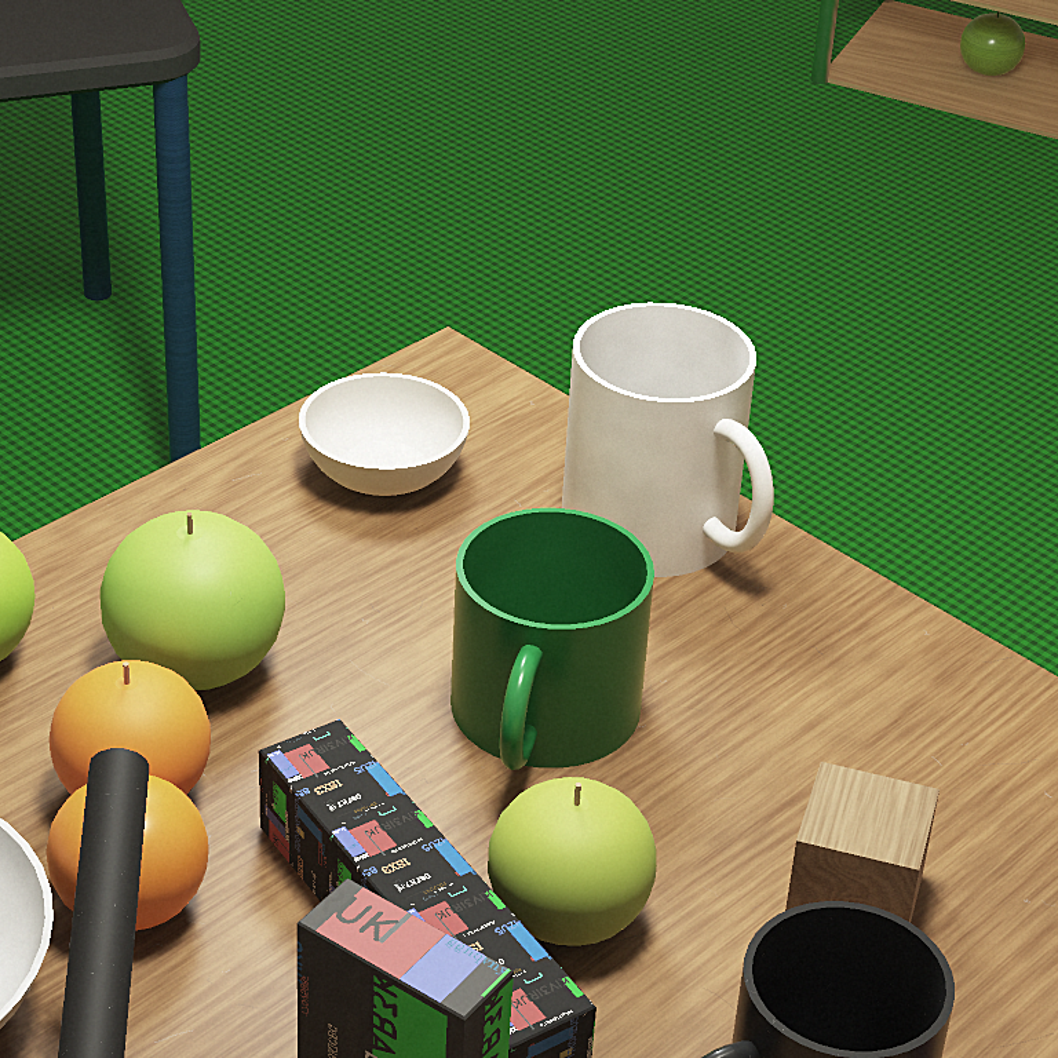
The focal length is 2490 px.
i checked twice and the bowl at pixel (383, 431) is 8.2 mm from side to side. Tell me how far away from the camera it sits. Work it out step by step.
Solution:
8.2 mm can't be right, so I'll go by the picture.
True size ~ 8.2 cm
Endpoints: (302, 434), (466, 434)
Size in the image = 466 - 302 = 164 px
Depth = focal length * true size / size in the image = 2490 * 8.2 / 164 = 124.5 cm
